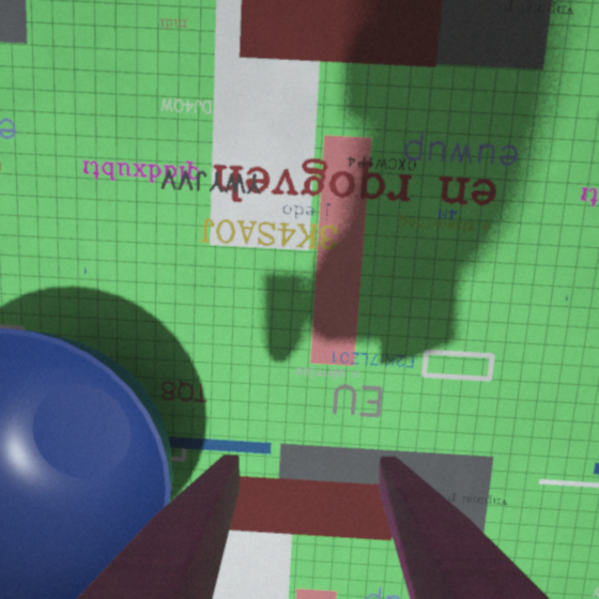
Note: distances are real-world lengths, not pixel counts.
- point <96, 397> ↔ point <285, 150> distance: 23 centimetres.
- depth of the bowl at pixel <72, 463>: 26 centimetres.
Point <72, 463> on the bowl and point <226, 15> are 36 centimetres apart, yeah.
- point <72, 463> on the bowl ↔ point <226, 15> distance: 36 centimetres.
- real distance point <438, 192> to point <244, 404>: 22 centimetres.
